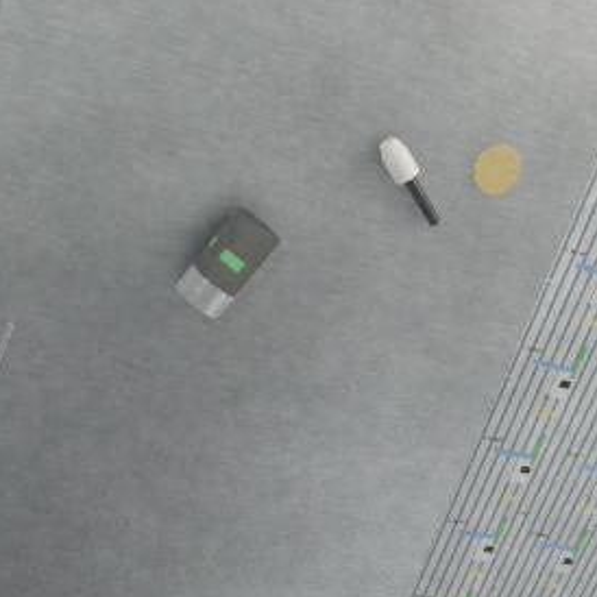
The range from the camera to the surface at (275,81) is 41 cm.
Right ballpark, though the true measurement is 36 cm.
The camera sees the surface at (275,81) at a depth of 36 cm.
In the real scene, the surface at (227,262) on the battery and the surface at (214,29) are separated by 9 cm, point to point.
